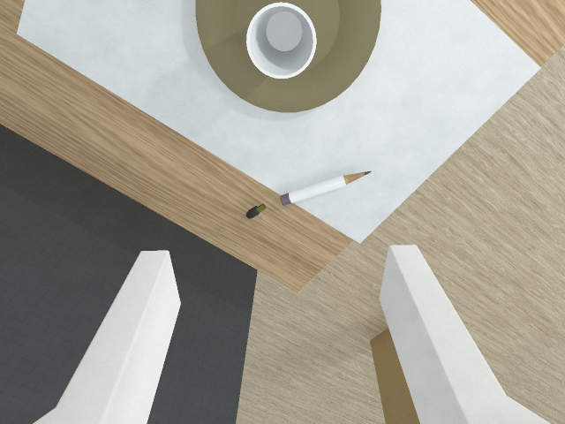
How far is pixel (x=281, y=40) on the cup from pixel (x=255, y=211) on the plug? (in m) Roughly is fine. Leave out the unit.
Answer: 0.23
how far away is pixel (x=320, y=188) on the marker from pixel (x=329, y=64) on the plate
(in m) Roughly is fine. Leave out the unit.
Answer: 0.16
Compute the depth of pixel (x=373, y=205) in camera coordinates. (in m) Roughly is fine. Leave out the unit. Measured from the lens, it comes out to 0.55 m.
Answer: 0.55
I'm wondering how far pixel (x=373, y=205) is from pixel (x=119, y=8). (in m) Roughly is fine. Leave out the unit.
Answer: 0.41
